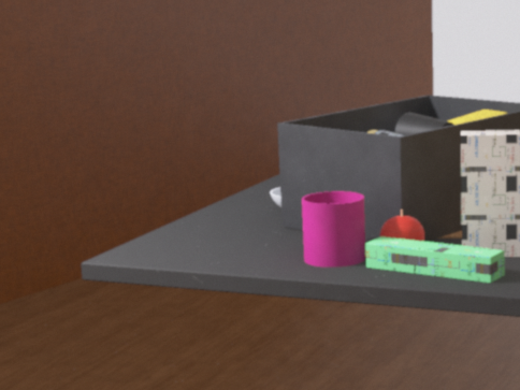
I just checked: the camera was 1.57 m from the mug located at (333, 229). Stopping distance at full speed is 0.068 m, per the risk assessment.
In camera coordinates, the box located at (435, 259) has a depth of 1.52 m.
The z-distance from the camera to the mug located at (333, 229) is 1.57 m.
